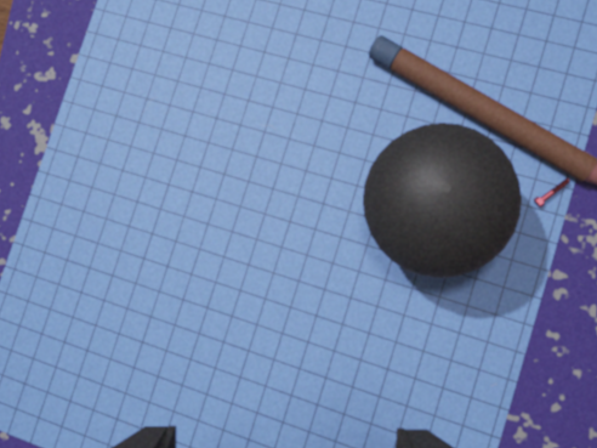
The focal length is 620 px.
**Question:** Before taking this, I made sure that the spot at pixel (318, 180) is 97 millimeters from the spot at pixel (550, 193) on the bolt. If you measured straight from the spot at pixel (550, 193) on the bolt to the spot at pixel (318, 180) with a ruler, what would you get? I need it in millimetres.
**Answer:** 97 millimeters.

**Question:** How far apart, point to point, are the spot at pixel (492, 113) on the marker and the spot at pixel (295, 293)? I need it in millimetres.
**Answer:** 112 millimeters.

